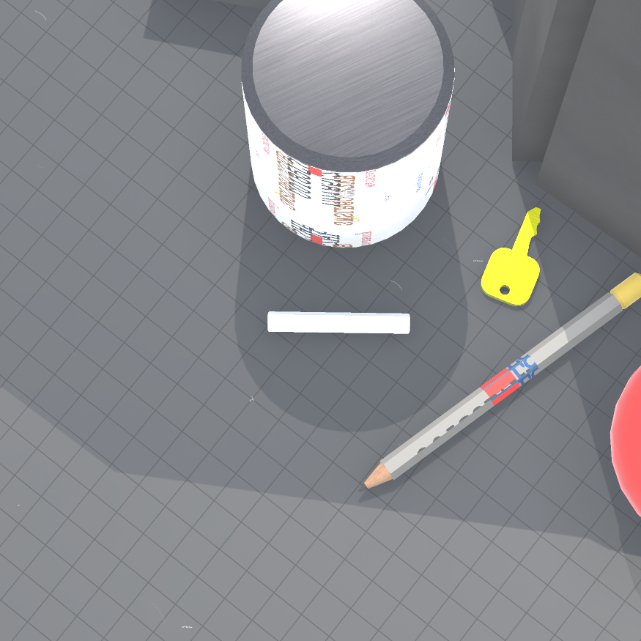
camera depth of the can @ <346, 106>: 73.5cm
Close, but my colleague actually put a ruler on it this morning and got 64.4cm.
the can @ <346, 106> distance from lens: 64.4cm
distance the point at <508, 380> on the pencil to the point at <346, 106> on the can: 12.4cm
